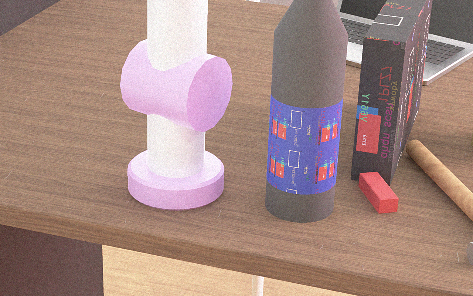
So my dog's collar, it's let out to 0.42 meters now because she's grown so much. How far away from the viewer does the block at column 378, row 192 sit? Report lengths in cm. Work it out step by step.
Actual span ~ 3.1 cm
Edge pixels: (368, 199), (387, 185)
Span in the image = sqrt((387 - 368)**2 + (199 - 185)**2) = 24 px
Focal length ~ 990 px
Depth = focal length * actual span / span in the image = 990 * 3.1 / 24 = 127.9 cm
